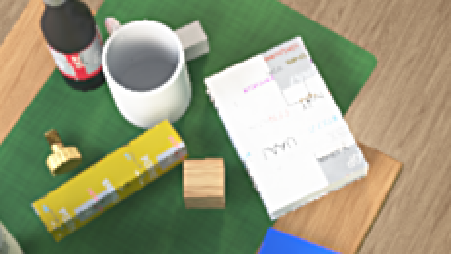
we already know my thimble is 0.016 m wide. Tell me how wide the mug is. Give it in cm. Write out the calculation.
Distance ~ 173.1 cm
Opposite edges: (108, 78), (182, 60)
Apparent size = sqrt((182 - 108)**2 + (78 - 60)**2) = 76 px
Focal length ~ 1460 px
True size = distance * apparent size / focal length = 173.1 * 76 / 1460 = 9.0 cm
